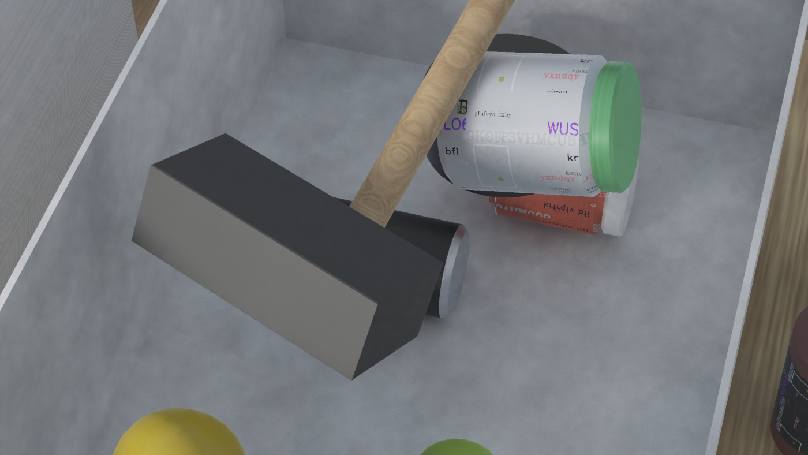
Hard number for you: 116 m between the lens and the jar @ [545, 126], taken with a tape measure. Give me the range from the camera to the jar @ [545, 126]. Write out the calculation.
116 m can't be right, so I'll go by the picture.
Actual span ≈ 8.7 cm
Edges: (535, 193), (543, 53)
Apparent span = √((543 − 535)² + (193 − 53)²) = 140 px
Focal length ≈ 1850 px
Depth = focal length × actual span / apparent span = 1850 × 8.7 / 140 = 115.0 cm
